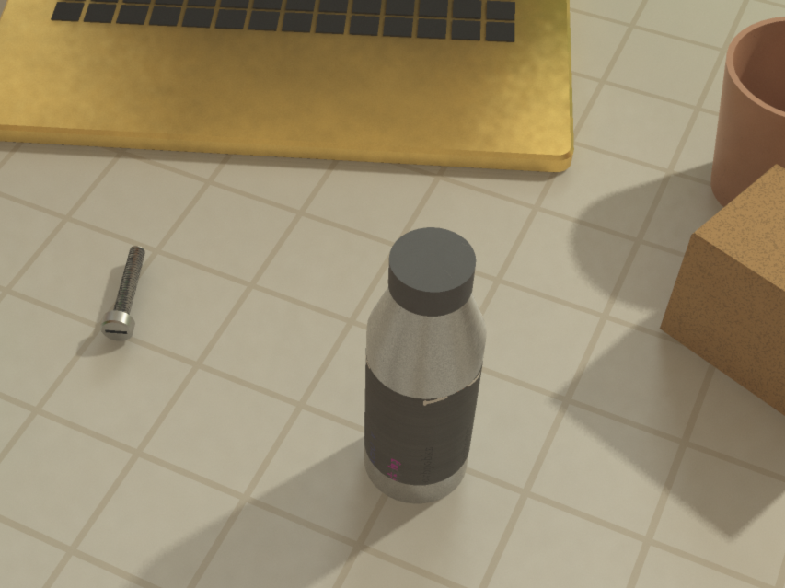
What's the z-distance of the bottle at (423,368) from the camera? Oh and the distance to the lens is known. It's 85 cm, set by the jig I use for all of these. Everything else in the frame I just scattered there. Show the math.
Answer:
Distance from the camera ≈ 85.0 cm (your figure)
There's nothing to calculate: the depth is 85.0 cm.
